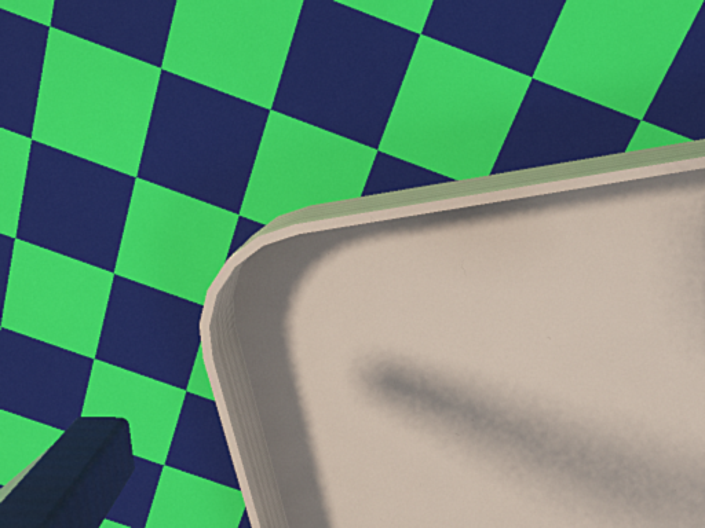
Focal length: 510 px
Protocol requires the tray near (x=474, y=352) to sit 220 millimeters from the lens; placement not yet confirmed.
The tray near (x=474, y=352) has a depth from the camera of 141 millimeters.
